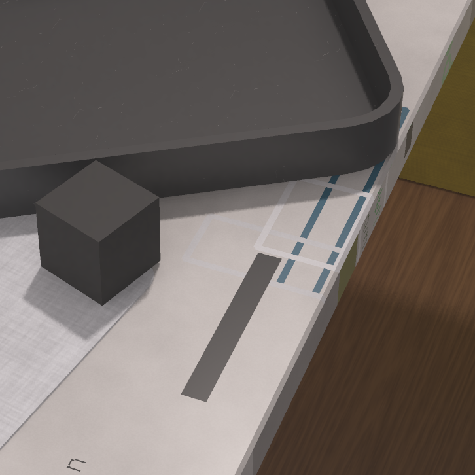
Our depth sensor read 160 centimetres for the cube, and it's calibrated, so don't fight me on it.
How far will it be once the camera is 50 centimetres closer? 110 centimetres
